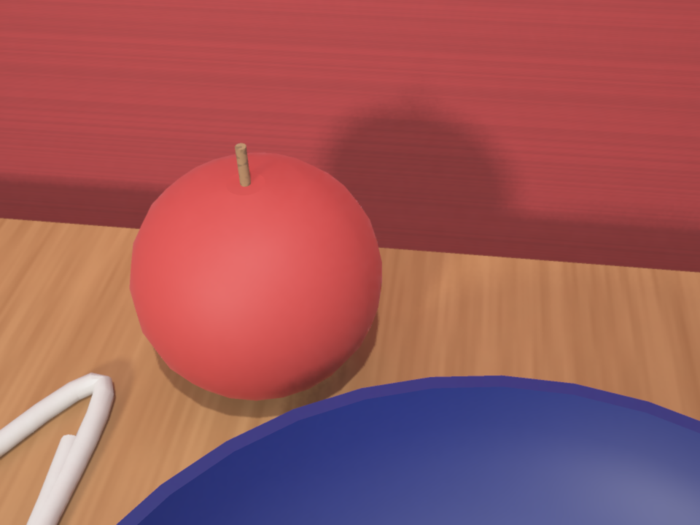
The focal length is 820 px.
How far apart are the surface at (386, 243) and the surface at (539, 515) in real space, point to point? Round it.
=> About 7 inches.
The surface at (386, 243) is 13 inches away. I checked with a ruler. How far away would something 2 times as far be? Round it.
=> 26 inches.
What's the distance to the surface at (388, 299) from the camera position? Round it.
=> About 9 inches.
